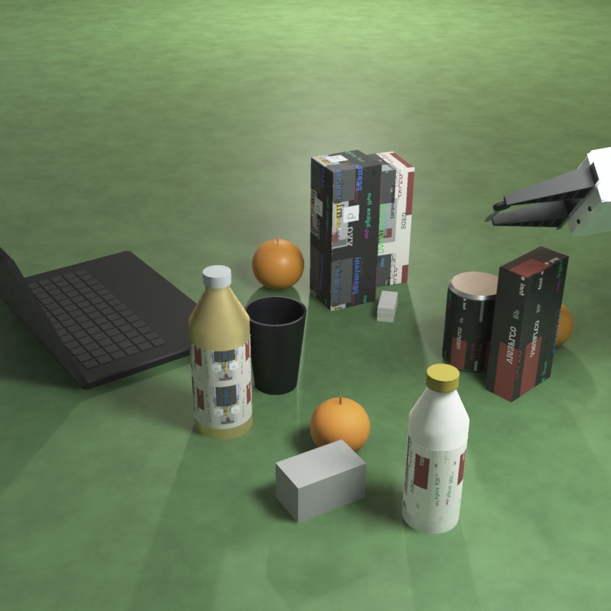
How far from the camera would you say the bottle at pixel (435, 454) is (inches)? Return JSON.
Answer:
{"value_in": 34.3}
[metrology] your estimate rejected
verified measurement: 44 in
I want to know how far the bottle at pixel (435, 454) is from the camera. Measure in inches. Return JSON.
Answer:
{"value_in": 44}
